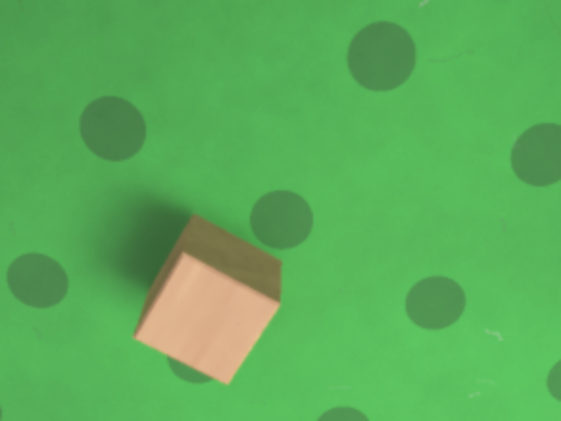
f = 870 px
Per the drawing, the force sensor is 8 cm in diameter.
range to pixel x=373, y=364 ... 22 cm.
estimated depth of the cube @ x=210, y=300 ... 19 cm.
